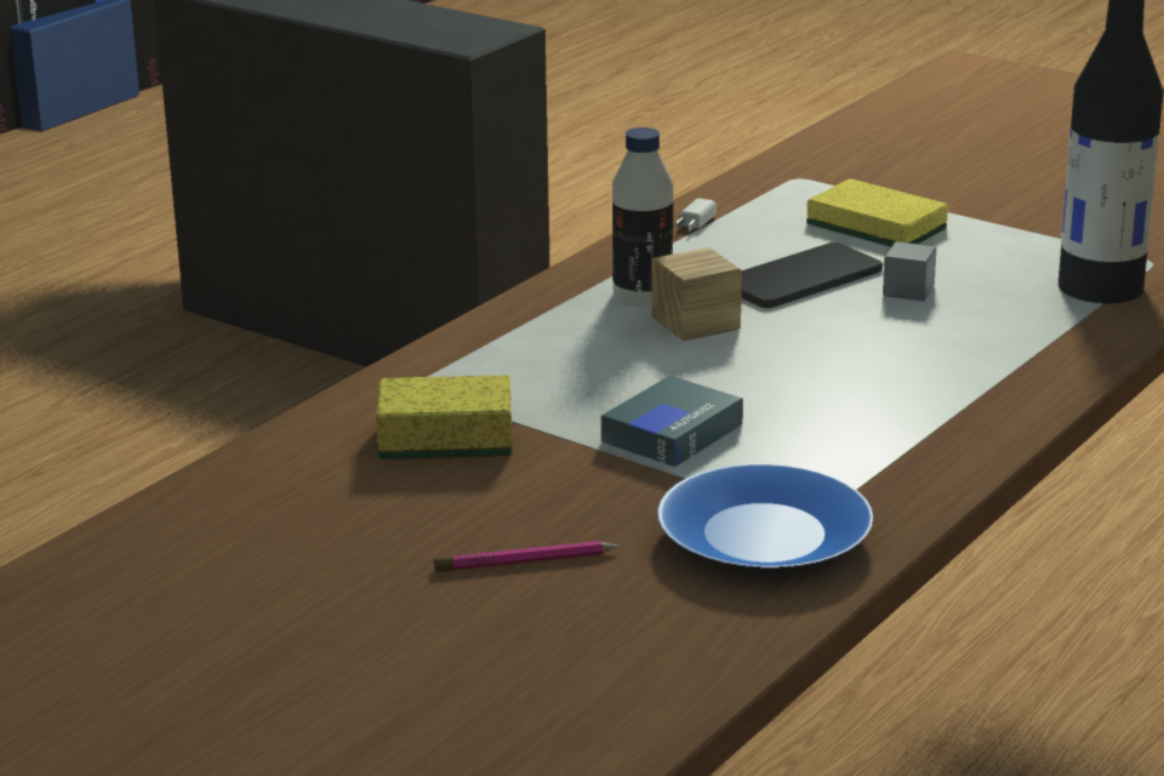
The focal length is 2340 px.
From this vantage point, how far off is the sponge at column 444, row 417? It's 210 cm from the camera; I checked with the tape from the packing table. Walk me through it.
Depth = 210.0 cm, as given
No estimate is needed, so the answer is 210.0 cm.
